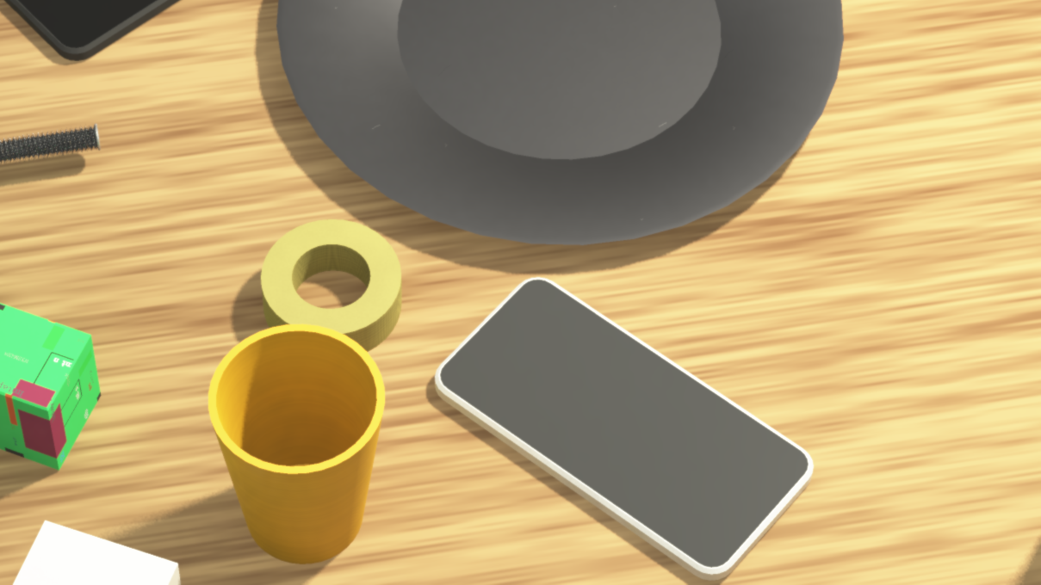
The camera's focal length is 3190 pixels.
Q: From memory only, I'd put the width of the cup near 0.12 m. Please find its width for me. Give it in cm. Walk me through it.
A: Distance ≈ 117.9 cm
Opposite edges: (214, 427), (374, 457)
Size in the image = sqrt((374 - 214)^2 + (457 - 427)^2) = 163 px
Physical size = distance * size in the image / focal length = 117.9 * 163 / 3190 = 6.0 cm
